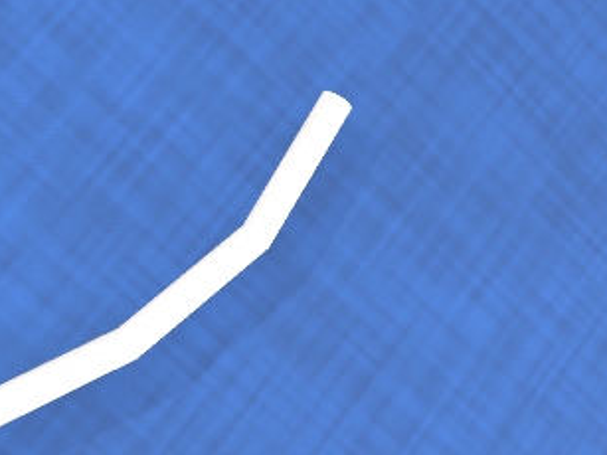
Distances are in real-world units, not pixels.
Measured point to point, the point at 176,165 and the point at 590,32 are 3.7 inches apart.
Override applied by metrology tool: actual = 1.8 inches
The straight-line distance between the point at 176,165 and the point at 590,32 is 1.8 inches.
